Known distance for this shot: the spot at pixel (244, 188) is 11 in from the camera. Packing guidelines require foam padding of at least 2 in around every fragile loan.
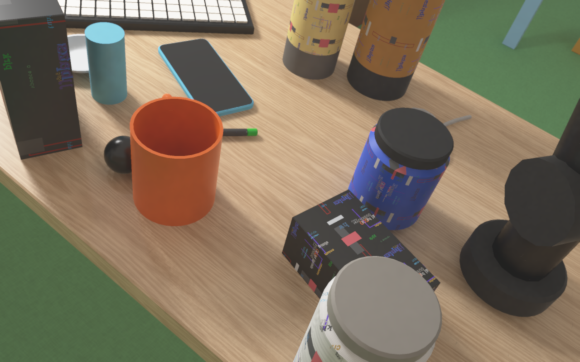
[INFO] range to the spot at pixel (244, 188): 11 in.
